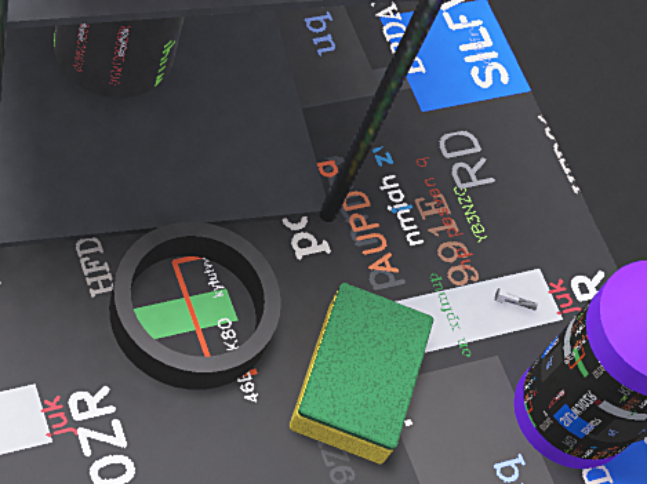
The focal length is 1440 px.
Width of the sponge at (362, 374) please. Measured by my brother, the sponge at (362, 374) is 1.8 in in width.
1.8 in
